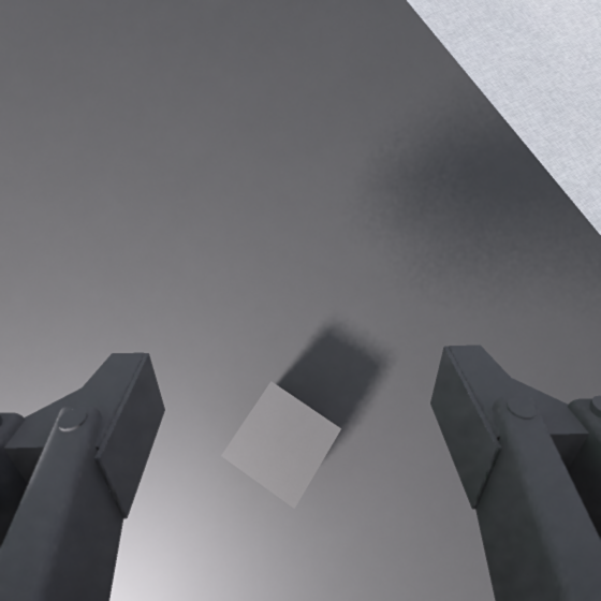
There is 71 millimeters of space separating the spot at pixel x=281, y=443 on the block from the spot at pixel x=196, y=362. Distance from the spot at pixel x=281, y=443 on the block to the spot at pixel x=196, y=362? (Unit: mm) 71 millimeters
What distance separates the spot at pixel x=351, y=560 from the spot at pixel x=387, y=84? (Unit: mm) ~293 millimeters
